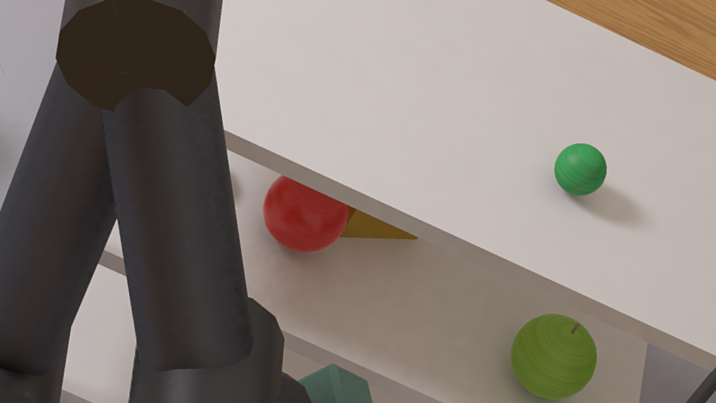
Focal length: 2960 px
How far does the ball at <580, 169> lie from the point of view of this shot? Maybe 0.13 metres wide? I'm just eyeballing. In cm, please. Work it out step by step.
Physical size: about 3.5 cm
Endpoints: (554, 169), (606, 169)
Apparent size = 606 - 554 = 52 px
Distance from the camera = focal length * physical size / apparent size = 2960 * 3.5 / 52 = 199.2 cm
